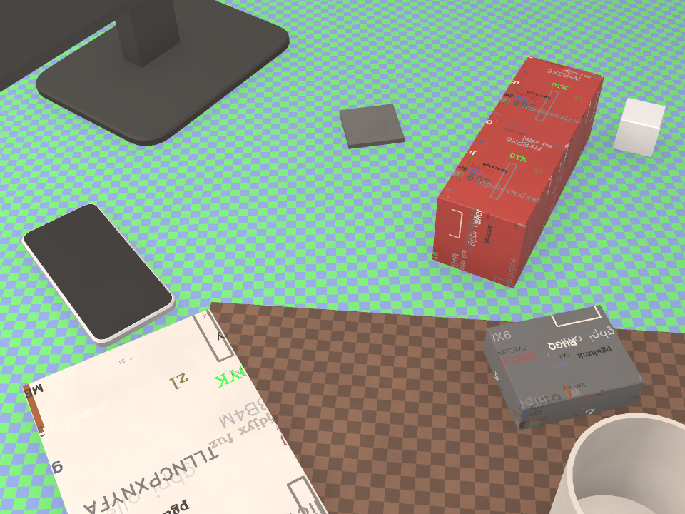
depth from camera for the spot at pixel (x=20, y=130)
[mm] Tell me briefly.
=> Looks like 814 mm.
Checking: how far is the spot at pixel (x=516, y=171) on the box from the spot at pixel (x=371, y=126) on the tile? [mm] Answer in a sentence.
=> I'd say 185 mm.
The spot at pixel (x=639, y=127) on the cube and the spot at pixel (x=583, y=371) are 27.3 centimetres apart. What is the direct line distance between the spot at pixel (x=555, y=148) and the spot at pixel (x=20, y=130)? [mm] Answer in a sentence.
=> It comes to 489 mm.
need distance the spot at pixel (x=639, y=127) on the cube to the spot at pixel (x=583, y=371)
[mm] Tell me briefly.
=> 273 mm, as you mentioned.
